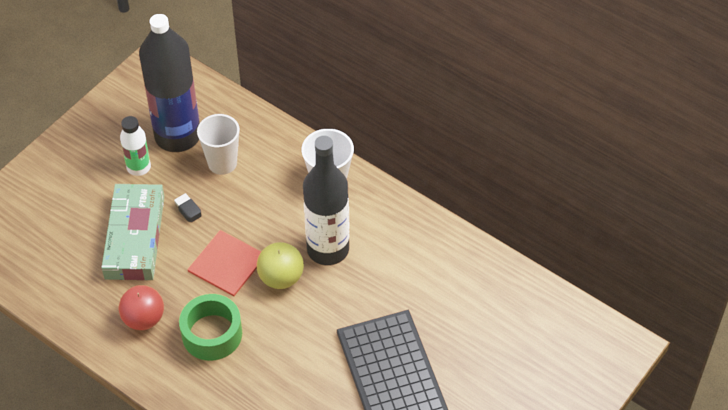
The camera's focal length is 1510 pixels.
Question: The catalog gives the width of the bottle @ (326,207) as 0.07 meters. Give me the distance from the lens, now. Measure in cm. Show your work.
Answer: Real span = 7.0 cm (given)
Edge pixels: (303, 201), (347, 200)
Span in the image = √((347 - 303)² + (201 - 200)²) = 44 px
Depth = focal length × real span / span in the image = 1510 × 7.0 / 44 = 240.2 cm
